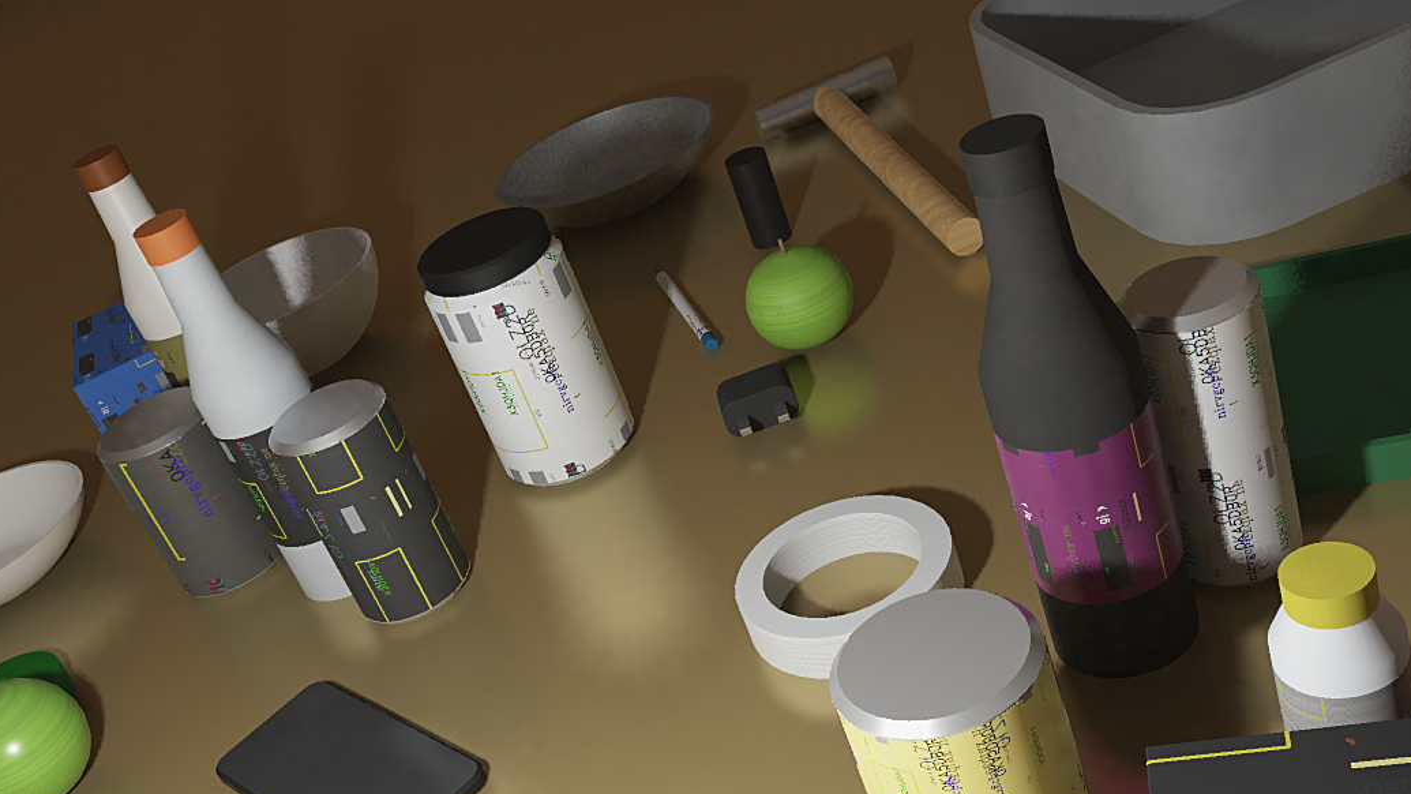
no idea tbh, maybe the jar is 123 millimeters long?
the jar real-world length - 159 millimeters
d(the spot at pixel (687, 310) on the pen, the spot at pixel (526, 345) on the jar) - 192 millimeters
